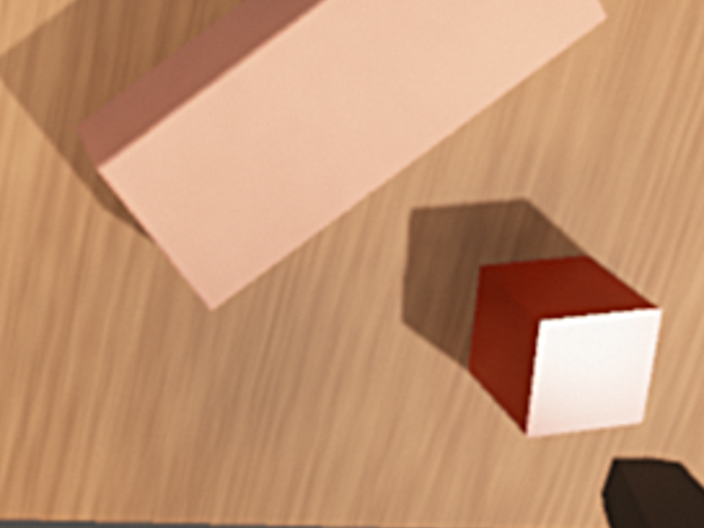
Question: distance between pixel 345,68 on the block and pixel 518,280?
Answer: roughly 7.5 cm

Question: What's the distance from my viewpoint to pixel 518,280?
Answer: roughly 27.7 cm

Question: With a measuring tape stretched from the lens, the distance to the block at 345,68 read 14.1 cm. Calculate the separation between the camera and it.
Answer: 14.1 cm

